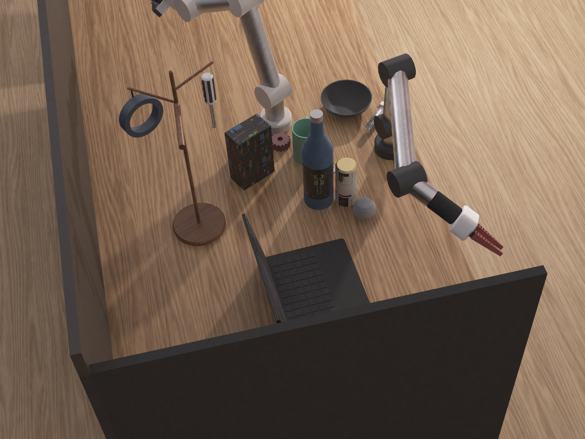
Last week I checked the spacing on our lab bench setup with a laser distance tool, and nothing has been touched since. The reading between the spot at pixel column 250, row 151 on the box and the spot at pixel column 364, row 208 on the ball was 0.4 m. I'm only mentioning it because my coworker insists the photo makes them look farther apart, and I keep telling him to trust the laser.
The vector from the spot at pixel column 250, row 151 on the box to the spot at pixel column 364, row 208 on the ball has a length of 0.4 m.
